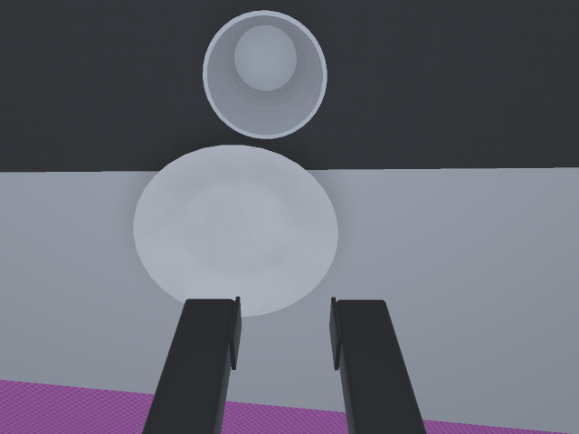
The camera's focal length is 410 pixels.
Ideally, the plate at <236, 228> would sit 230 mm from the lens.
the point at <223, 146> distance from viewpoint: 392 mm
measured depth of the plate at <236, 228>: 460 mm
